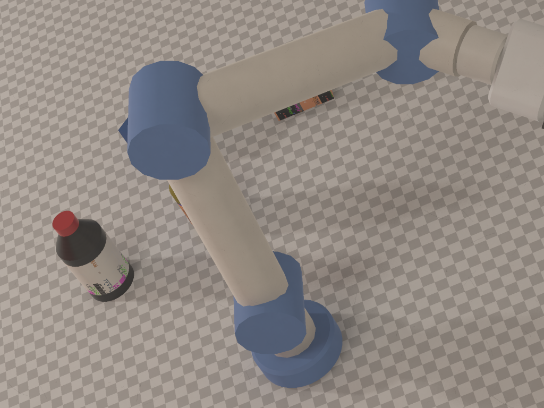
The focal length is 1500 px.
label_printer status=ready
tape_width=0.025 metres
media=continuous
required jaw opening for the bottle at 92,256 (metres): 0.06
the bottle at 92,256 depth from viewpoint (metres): 1.85
